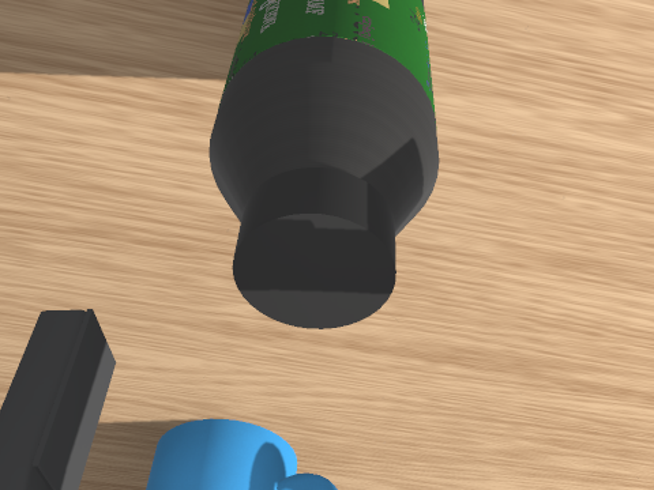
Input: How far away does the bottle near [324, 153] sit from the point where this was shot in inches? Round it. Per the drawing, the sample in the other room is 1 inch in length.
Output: Looks like 5 inches.
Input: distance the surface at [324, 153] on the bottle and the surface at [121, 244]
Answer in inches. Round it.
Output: Straight line: 7 inches.
